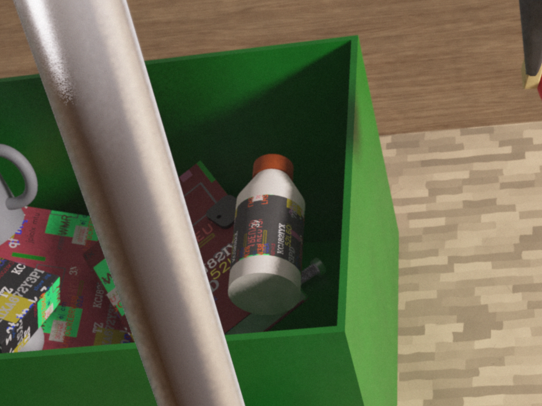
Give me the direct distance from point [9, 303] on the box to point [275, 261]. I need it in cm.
21.2 cm
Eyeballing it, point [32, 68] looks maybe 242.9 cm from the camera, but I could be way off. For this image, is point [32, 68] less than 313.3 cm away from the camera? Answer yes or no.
yes
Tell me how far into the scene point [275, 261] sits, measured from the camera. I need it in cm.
97.8 cm
